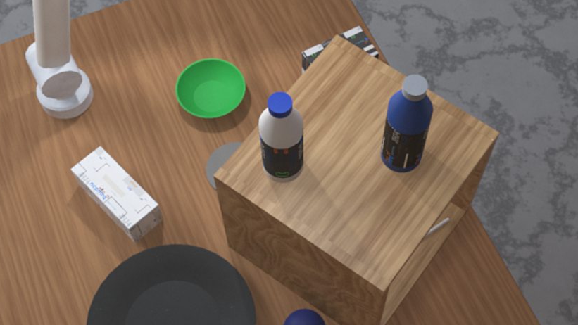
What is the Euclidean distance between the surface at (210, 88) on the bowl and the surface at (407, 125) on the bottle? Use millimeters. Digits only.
567
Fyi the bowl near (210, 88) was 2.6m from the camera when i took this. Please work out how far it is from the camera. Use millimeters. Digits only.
2600
